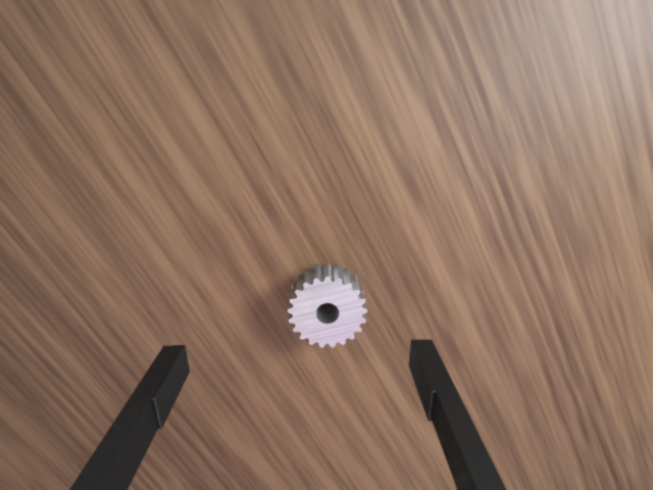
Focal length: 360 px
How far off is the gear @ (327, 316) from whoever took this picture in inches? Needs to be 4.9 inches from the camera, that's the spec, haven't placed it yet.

8.5 inches

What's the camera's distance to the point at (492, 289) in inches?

8.9 inches

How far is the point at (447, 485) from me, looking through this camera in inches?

11 inches

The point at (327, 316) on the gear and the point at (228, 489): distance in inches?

7 inches

